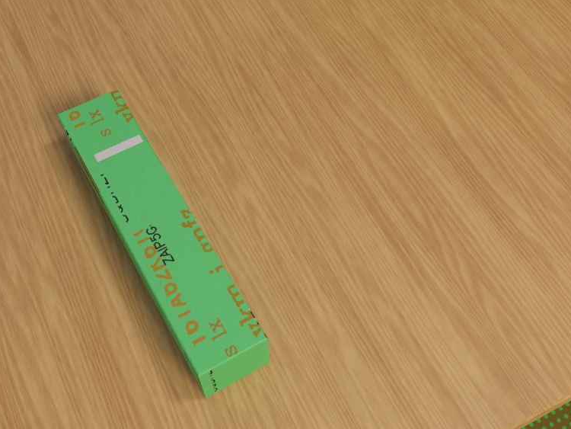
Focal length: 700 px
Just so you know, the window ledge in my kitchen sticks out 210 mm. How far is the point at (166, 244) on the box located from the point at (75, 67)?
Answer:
193 mm or so.
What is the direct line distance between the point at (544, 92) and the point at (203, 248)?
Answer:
275 mm or so.
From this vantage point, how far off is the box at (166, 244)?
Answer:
About 396 mm.
